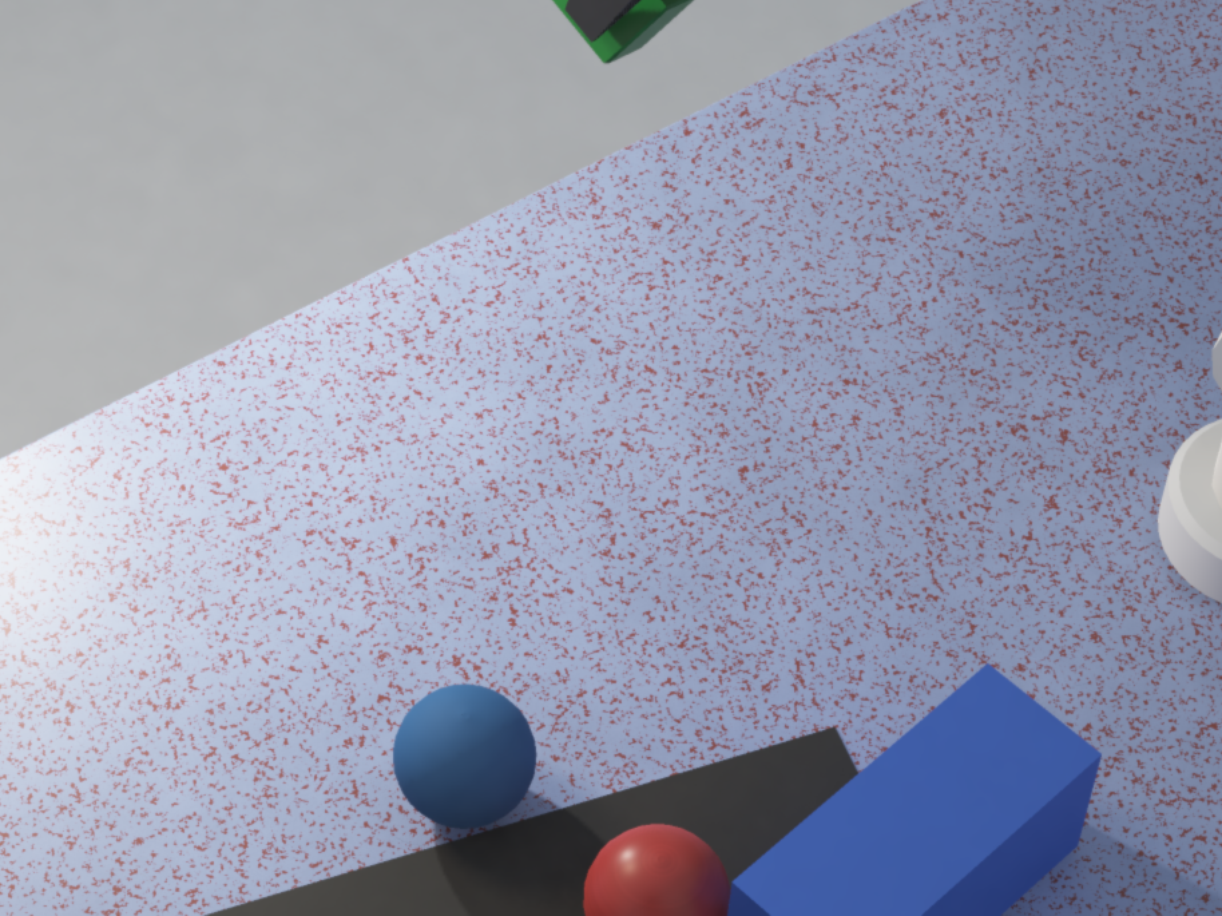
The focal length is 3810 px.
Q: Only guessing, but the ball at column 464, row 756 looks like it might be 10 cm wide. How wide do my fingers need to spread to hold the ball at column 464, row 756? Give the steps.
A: Distance from the camera ≈ 148.6 cm
Edge pixels: (393, 756), (535, 756)
Span in pixels = 535 − 393 = 142 px
Real span = distance from the camera × span in pixels ÷ focal length = 148.6 × 142 ÷ 3810 = 5.5 cm
